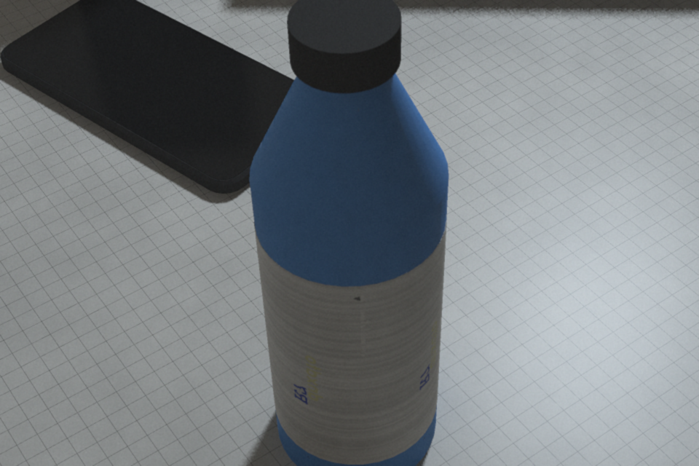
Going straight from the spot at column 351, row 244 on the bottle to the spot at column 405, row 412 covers 89 mm.
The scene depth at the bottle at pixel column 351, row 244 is 328 mm.
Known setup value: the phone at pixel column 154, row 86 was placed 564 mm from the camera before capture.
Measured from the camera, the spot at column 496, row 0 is 621 mm away.
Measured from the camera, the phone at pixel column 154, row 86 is 564 mm away.
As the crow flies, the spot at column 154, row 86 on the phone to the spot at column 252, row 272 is 125 mm.
